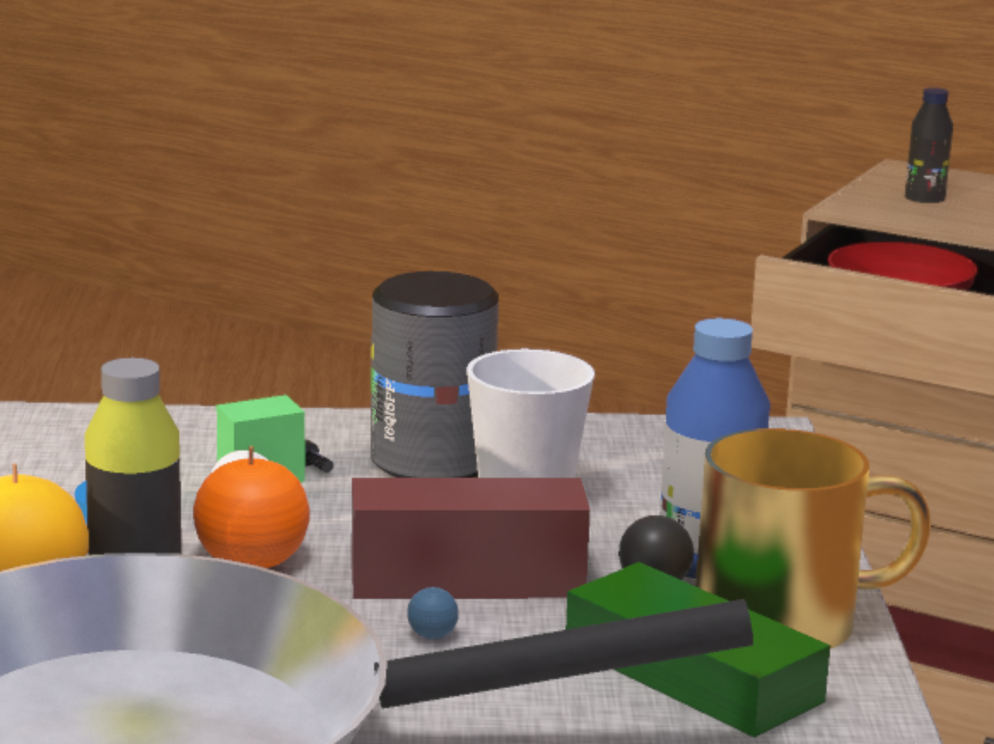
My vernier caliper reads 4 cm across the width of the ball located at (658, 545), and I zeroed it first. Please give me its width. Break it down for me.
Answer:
Physical size ≈ 4.0 cm (from the question)
No estimate is needed, so the answer is 4.0 cm.
